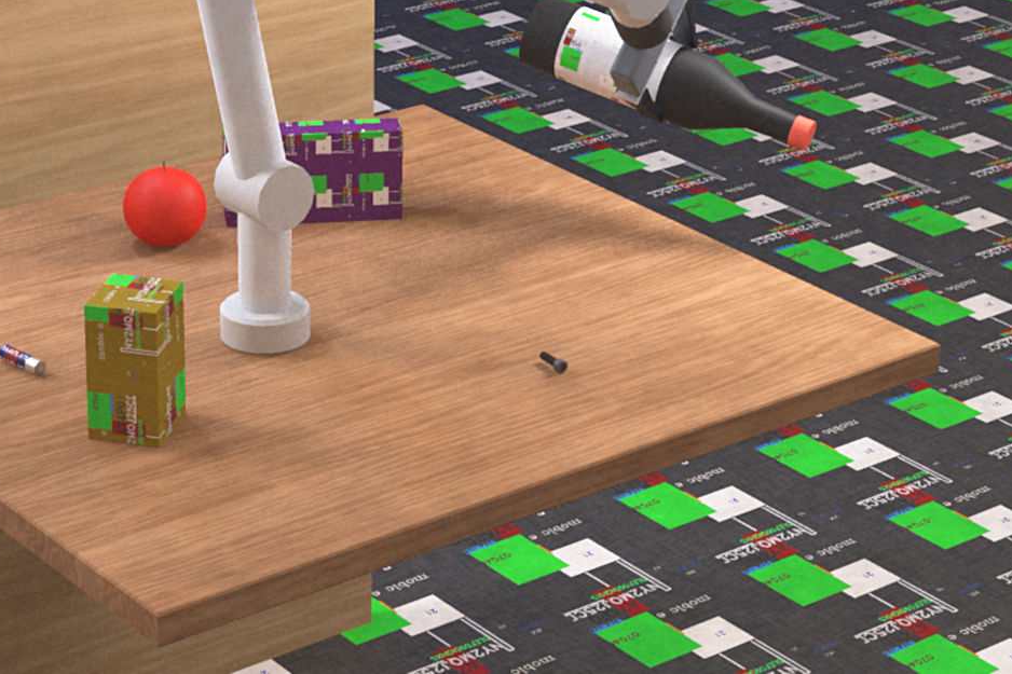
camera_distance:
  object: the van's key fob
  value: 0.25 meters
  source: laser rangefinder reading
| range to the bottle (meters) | 3.05 |
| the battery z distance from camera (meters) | 2.76 |
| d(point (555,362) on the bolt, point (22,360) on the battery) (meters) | 0.47 |
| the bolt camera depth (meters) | 2.78 |
